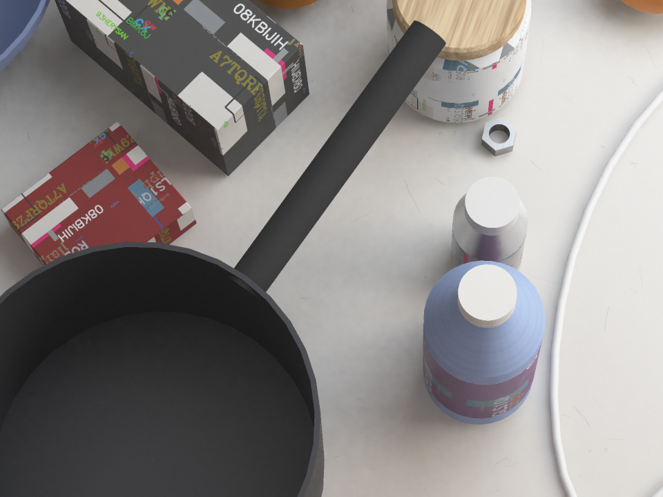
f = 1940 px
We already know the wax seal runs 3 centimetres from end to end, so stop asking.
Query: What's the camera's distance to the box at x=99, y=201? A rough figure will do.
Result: about 114 centimetres
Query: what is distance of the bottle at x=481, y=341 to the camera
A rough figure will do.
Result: about 101 centimetres
